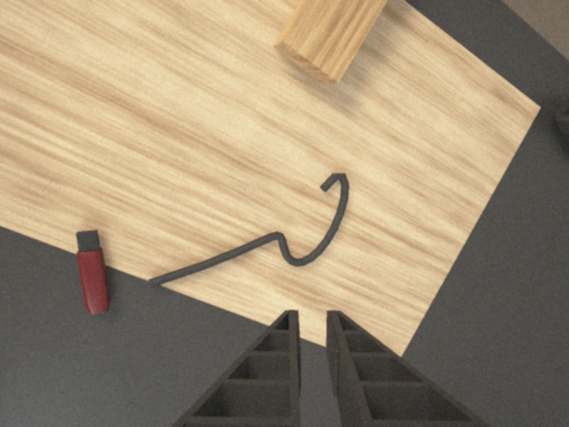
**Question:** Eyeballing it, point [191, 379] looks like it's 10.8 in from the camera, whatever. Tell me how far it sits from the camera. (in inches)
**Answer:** I'd say 11.9 in.

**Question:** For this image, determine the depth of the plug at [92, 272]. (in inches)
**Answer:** Estimated at 10 in.

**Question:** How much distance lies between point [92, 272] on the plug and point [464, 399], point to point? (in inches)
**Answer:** My estimate is 13.3 in.

